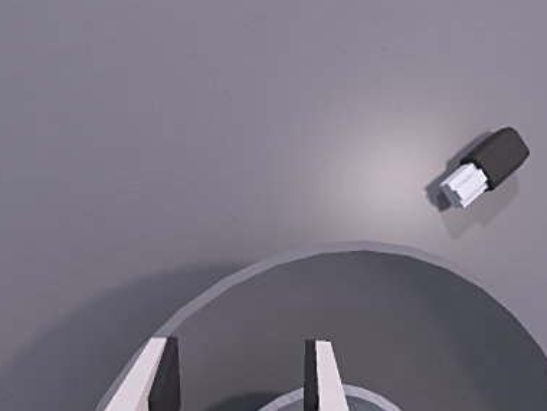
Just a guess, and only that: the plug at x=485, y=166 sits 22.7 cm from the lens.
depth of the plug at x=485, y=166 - 24.4 cm
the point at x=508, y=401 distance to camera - 22.7 cm
